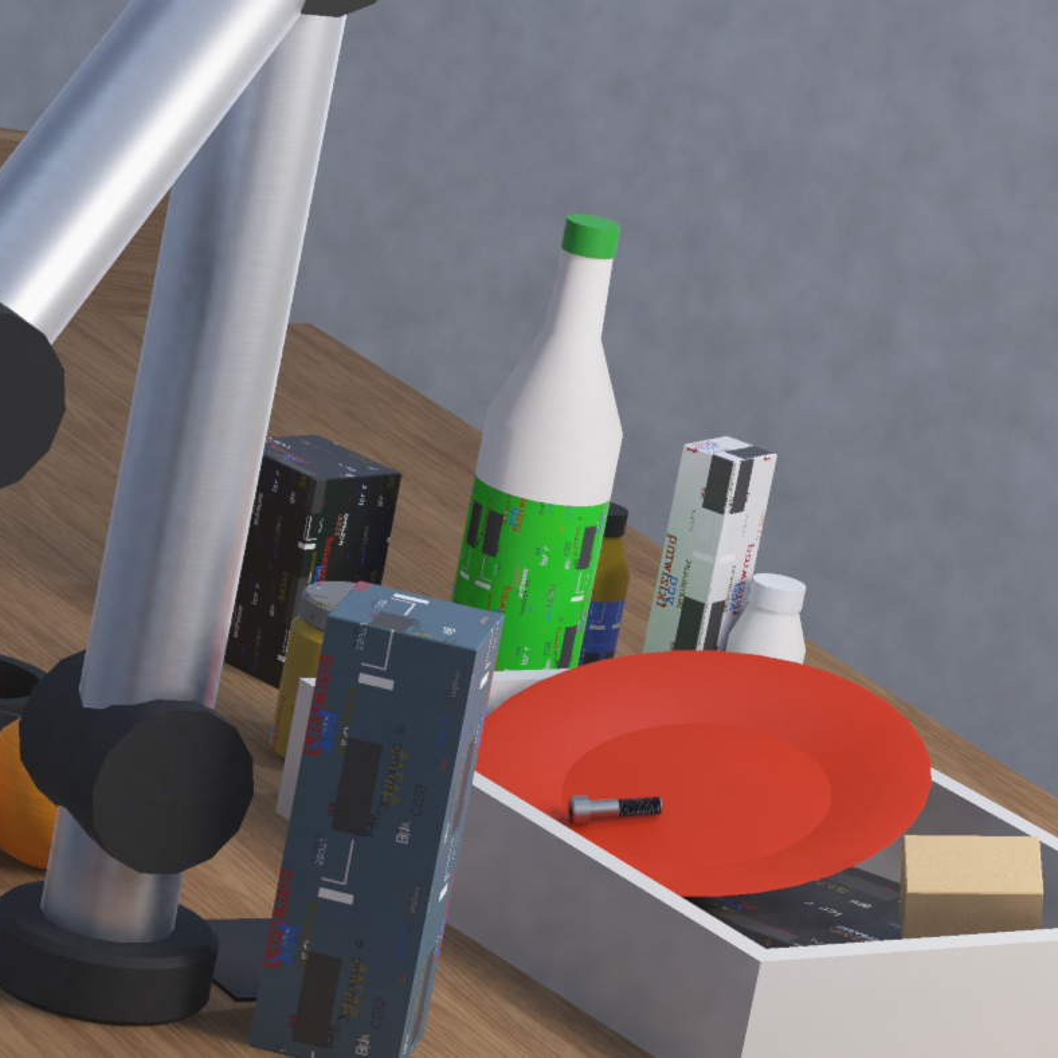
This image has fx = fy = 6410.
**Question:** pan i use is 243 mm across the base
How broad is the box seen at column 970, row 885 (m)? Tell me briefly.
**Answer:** Close to 0.05m.

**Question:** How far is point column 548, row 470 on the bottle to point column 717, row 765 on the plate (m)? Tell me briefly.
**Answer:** That's roughly 0.22m.

